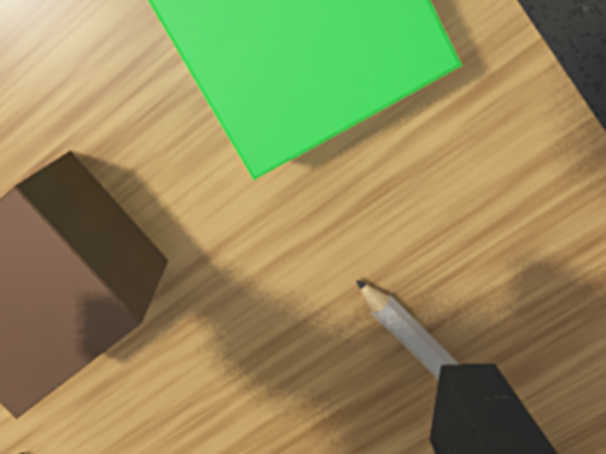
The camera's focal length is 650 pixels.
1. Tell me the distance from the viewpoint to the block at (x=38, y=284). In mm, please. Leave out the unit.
159
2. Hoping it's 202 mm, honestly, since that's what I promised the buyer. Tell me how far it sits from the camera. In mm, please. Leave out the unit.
159
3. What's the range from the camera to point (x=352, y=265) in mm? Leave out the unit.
213
